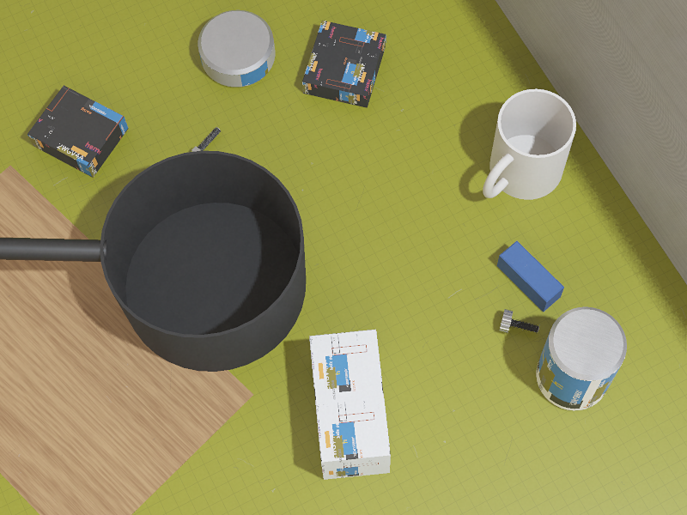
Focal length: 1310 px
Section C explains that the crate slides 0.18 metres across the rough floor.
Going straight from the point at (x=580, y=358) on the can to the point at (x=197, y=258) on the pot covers 0.42 metres.
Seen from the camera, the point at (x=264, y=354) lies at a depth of 1.35 metres.
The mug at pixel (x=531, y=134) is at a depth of 1.44 metres.
